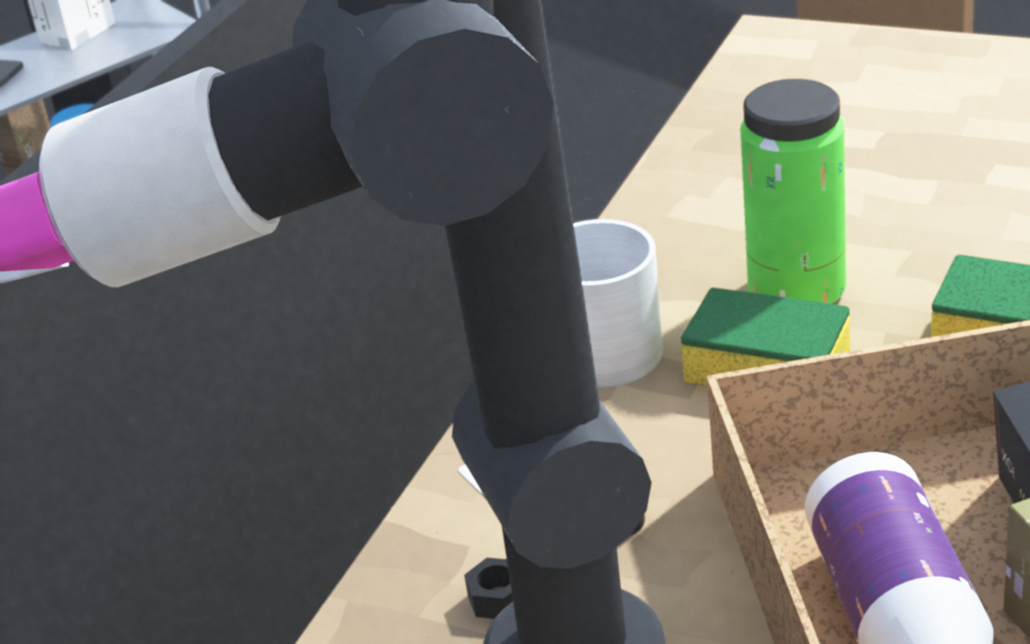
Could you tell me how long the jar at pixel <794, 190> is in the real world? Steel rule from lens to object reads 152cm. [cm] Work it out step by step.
Depth ≈ 152.0 cm (your figure)
Endpoints: (791, 78), (795, 298)
Size in pixels = √((795 − 791)² + (298 − 78)²) = 220 px
Focal length ≈ 1830 px
Real size = depth × size in pixels / focal length = 152.0 × 220 / 1830 = 18.3 cm
